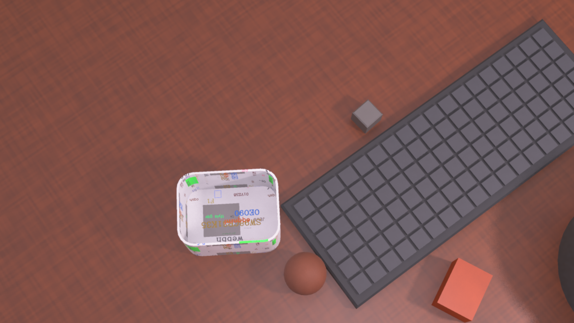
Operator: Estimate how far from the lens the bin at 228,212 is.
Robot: 78.3 cm
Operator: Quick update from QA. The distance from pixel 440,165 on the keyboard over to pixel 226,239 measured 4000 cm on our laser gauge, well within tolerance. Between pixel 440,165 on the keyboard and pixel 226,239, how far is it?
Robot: 4000 cm can't be right. It looks like about 23.6 cm.
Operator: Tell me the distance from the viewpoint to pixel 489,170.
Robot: 78.2 cm
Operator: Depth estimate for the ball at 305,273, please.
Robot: 72.7 cm
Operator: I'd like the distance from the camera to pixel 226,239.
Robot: 77.6 cm
